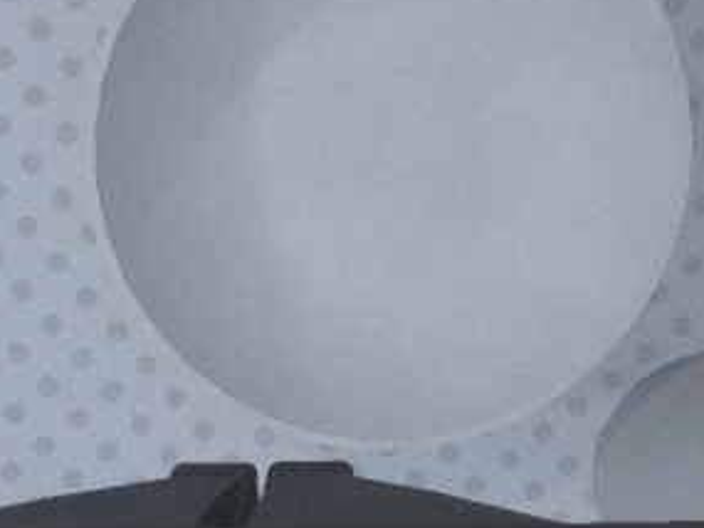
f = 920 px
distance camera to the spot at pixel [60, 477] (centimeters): 28.6
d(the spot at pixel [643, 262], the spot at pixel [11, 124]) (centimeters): 18.6
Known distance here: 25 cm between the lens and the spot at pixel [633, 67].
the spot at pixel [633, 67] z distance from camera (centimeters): 25
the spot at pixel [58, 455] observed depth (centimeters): 28.2
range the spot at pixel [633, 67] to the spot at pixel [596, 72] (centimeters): 1.1
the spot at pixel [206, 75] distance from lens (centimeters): 25.6
